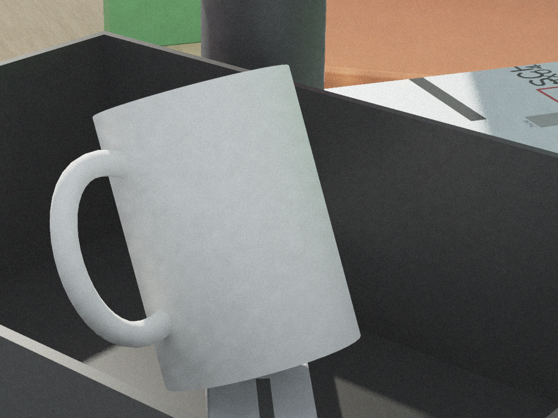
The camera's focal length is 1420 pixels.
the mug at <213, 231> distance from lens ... 521 mm
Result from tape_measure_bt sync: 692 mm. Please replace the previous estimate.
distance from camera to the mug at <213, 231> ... 692 mm
